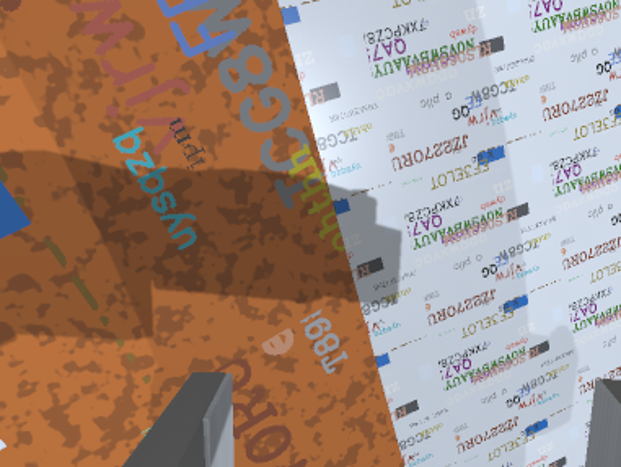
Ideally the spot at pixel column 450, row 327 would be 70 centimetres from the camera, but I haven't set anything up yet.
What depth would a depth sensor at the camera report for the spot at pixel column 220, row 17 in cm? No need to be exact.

Roughly 15 centimetres

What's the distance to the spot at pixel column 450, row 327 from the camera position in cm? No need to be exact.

Roughly 19 centimetres

